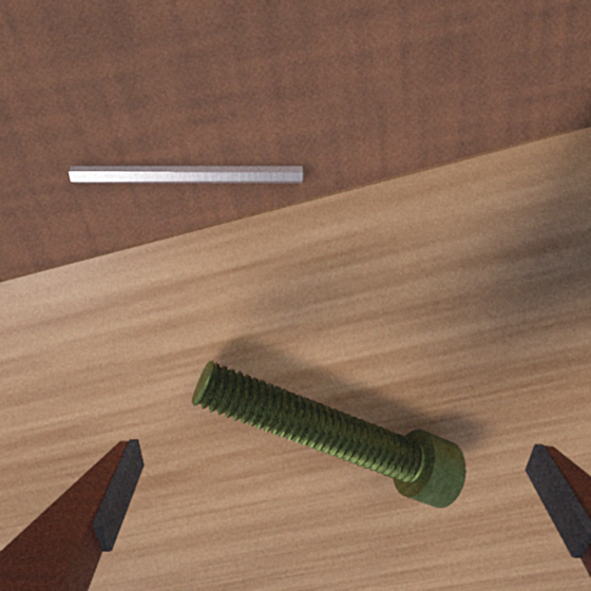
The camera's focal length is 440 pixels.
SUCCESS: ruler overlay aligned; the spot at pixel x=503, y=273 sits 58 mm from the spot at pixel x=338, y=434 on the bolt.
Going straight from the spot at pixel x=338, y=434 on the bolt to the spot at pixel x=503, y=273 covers 58 mm.
